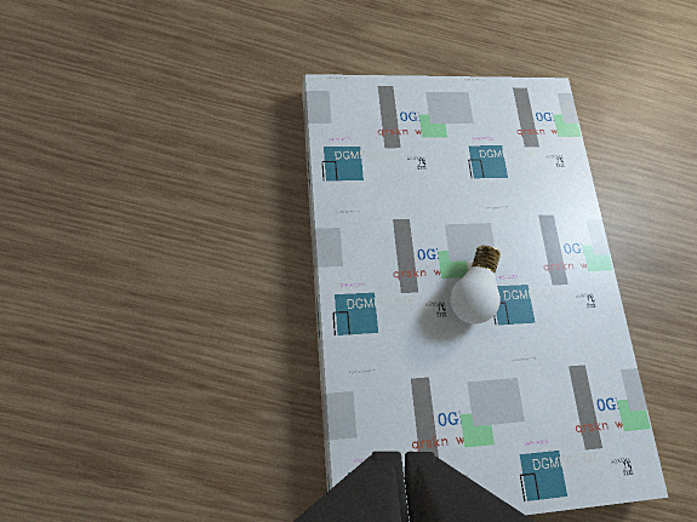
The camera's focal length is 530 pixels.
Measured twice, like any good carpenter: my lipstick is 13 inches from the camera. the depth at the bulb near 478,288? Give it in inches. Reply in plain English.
9.3 inches, roughly.
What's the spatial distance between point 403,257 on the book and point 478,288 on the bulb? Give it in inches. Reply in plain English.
Roughly 1.6 inches.
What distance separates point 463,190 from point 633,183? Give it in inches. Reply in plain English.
4.5 inches
